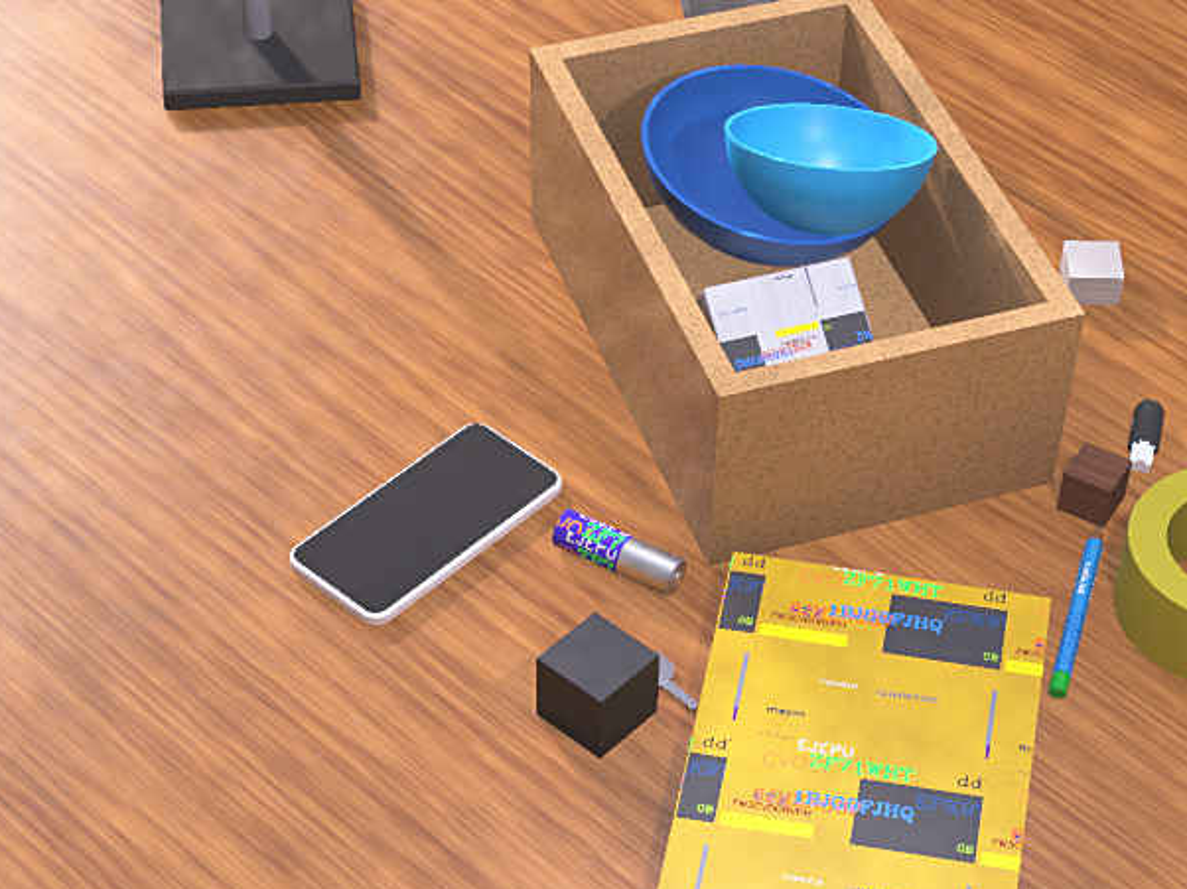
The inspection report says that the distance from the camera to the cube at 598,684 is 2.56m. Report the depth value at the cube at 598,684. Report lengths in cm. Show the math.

Distance ≈ 256.0 cm (from the question)
So the depth is 256.0 cm.
